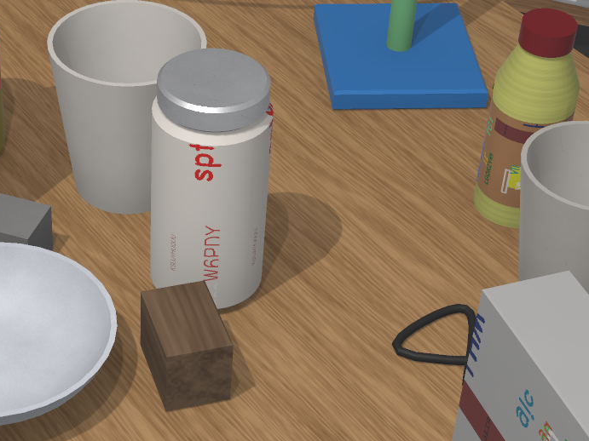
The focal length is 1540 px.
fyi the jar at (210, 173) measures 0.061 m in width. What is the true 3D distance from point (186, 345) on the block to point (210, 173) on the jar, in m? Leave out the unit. 0.088
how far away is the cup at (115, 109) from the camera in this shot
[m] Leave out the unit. 0.853
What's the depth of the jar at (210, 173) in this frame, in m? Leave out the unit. 0.783
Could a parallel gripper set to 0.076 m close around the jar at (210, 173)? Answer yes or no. Yes
